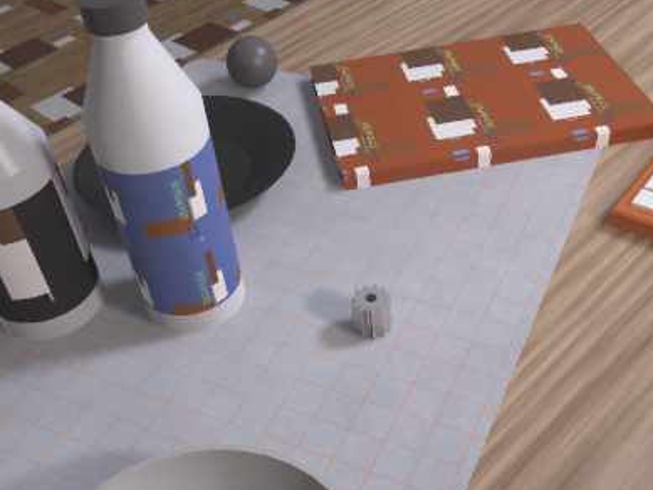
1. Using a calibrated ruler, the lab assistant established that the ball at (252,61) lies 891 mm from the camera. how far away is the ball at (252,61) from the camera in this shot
891 mm
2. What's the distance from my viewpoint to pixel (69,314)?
647 mm
